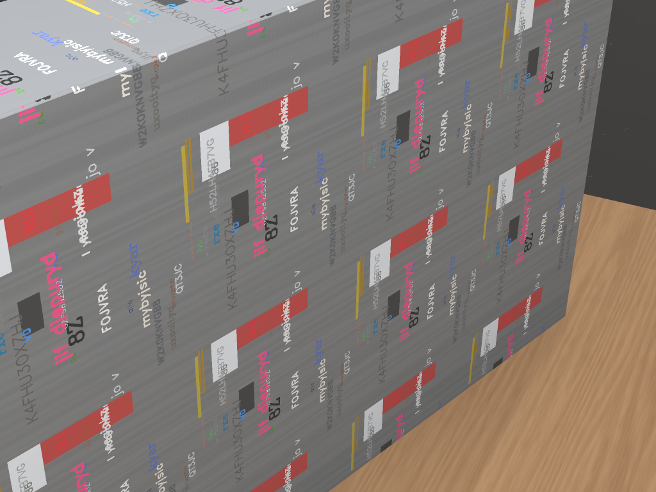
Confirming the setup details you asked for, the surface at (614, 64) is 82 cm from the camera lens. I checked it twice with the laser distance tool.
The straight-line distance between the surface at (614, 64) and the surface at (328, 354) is 50 cm.
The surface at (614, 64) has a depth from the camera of 82 cm.
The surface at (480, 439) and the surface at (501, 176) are 10 cm apart.
